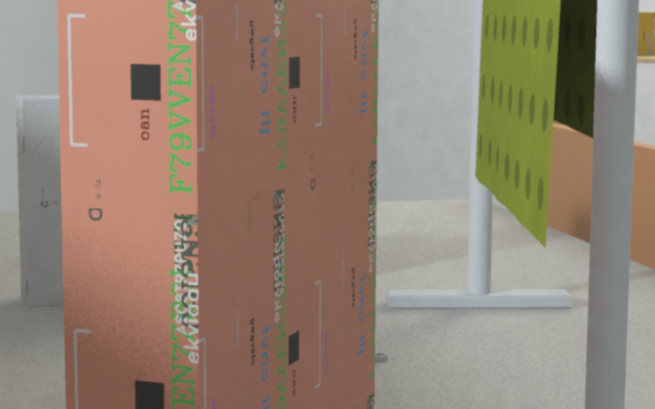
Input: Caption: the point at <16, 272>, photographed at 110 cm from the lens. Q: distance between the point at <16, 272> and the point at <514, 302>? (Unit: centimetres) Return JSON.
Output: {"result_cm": 38.7}
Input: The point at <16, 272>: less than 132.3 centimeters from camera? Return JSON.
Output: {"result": true}
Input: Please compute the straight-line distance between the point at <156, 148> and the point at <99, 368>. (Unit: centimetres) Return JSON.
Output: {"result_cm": 6.8}
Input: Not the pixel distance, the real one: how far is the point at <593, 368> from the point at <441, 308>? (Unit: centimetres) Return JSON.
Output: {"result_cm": 40.3}
